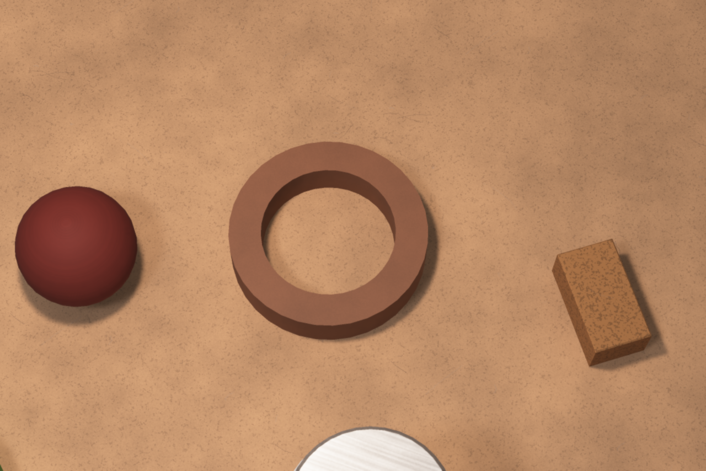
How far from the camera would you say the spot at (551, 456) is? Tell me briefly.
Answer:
0.837 m from the camera.
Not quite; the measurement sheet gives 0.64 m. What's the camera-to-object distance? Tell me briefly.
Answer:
The answer is 0.64 m.
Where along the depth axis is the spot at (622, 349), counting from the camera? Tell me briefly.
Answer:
0.645 m from the camera.
